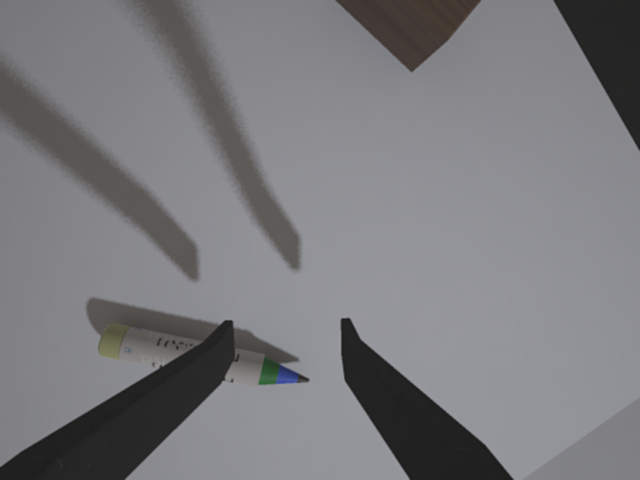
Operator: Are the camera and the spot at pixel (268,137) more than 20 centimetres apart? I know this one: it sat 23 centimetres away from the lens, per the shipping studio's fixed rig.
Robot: yep
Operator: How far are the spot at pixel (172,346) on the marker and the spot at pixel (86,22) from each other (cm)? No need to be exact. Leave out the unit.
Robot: 18
